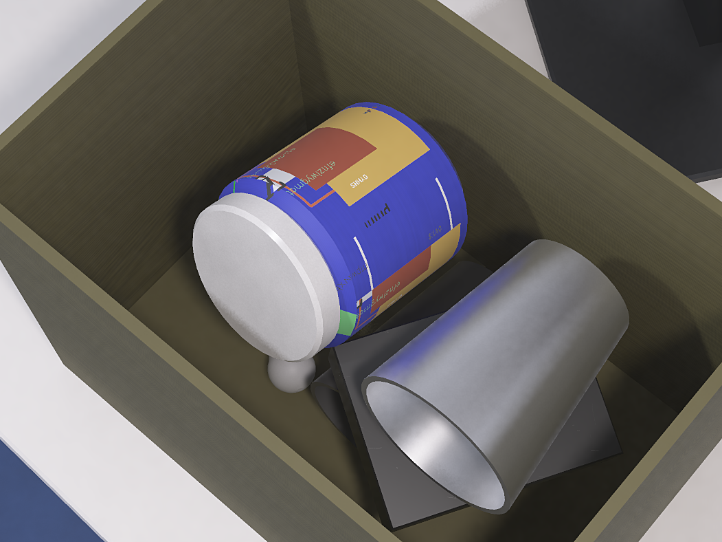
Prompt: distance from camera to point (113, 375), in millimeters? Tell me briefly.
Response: Point (113, 375) has a depth from the camera of 753 mm.

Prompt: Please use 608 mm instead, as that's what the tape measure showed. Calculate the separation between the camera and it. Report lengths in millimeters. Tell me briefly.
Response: Measured from the camera, point (113, 375) is 608 mm away.

